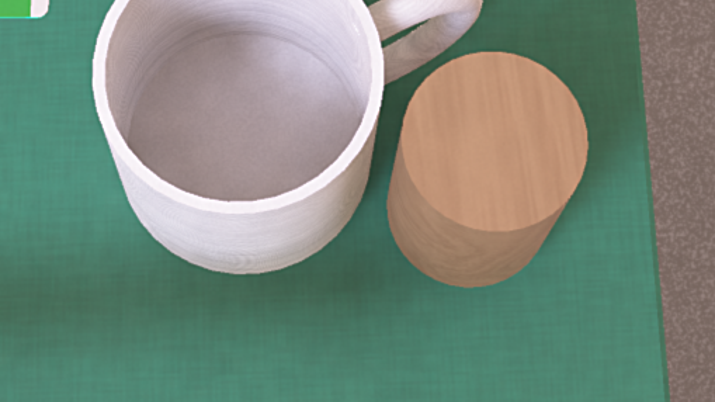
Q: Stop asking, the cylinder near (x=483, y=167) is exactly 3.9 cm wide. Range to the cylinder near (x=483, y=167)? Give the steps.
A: Real span = 3.9 cm (given)
Edge pixels: (399, 141), (568, 198)
Apparent span = sqrt((568 - 399)^2 + (198 - 141)^2) = 178 px
Focal length ≈ 1930 px
Depth = focal length * real span / apparent span = 1930 * 3.9 / 178 = 42.3 cm
